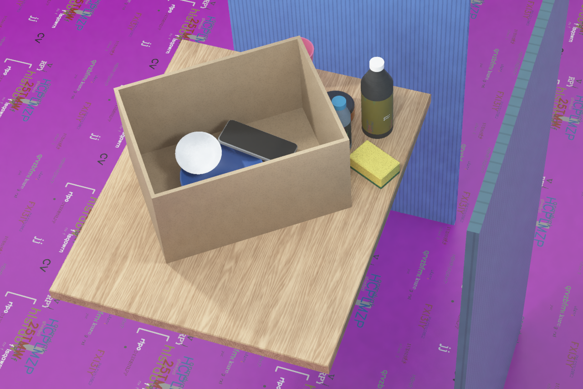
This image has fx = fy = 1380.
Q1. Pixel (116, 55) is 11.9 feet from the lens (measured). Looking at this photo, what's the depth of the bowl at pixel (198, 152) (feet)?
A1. 7.9

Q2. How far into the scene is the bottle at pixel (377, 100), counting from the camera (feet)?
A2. 7.8

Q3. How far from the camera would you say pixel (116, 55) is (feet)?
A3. 11.9

